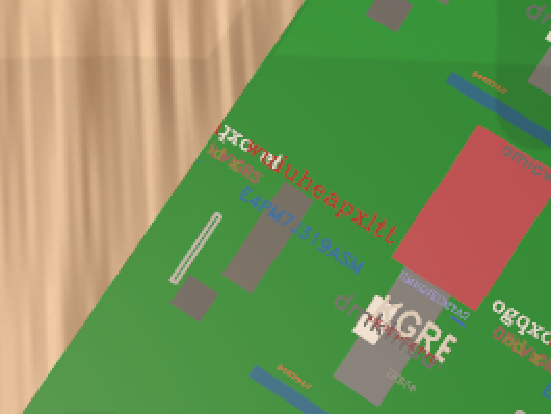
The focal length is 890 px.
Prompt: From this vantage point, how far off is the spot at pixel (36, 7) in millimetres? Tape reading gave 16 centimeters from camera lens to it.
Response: 160 mm.

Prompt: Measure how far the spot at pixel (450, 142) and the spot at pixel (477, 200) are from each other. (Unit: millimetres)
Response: Roughly 10 mm.

